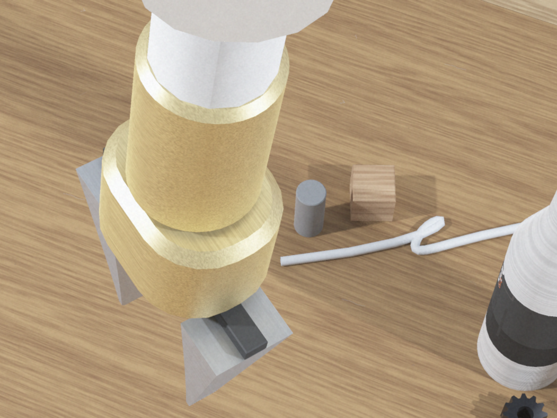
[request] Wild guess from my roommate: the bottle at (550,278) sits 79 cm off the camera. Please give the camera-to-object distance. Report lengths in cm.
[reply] about 87.5 cm
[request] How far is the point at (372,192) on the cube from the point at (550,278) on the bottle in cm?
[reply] about 19.7 cm
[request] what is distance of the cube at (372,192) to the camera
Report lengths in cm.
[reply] about 104.1 cm
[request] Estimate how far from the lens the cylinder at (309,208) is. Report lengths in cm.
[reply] about 101.9 cm
